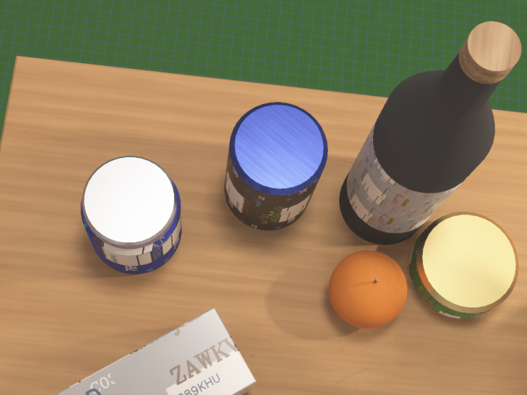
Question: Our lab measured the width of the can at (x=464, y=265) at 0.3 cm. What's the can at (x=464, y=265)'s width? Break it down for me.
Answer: 0.3 cm can't be right, so I'll go by the picture.
Distance from the camera: about 73.8 cm
Edge pixels: (426, 228), (501, 303)
Span in pixels = sqrt((501 - 426)^2 + (303 - 228)^2) = 106 px
Focal length: about 910 px
Physical span = distance from the camera * span in pixels / focal length = 73.8 * 106 / 910 = 8.6 cm
